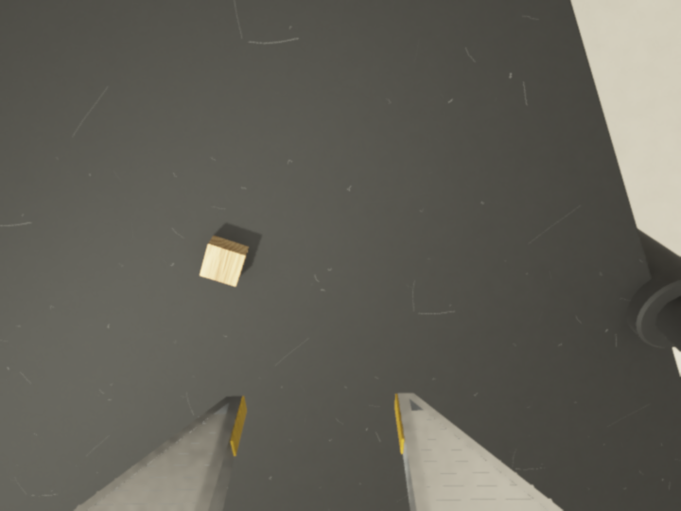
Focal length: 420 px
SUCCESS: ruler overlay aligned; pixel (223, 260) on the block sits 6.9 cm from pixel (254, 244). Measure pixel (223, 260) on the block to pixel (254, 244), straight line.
6.9 cm
